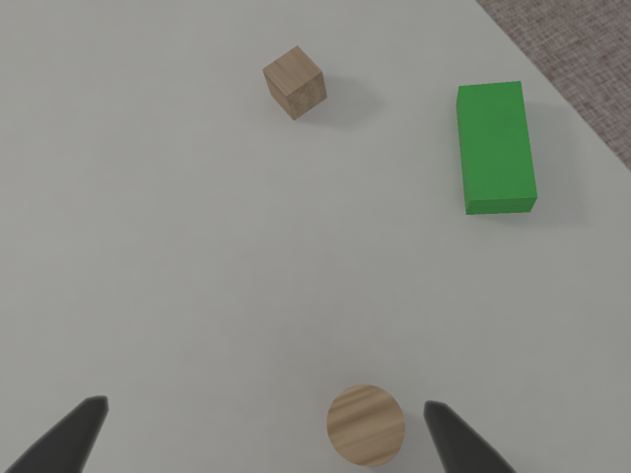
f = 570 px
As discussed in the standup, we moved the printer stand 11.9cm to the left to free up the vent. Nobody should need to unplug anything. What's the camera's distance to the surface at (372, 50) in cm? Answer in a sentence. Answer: The camera is 38.3cm from the surface at (372, 50).
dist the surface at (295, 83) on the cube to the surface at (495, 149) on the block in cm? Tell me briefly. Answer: Around 12.4cm.
